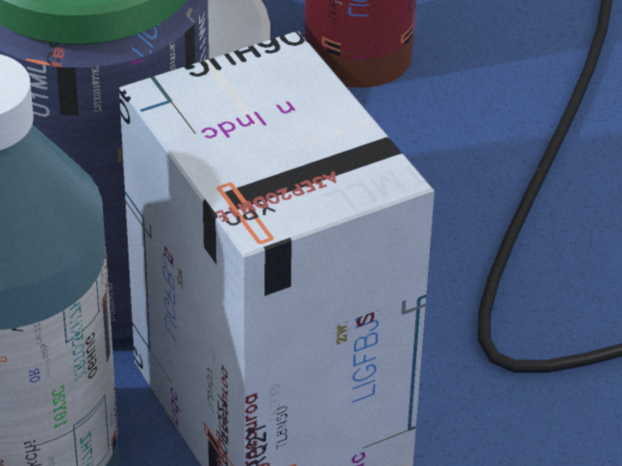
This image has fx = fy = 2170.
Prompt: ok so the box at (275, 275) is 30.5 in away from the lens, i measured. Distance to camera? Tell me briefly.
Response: No need to estimate: it's 30.5 in.

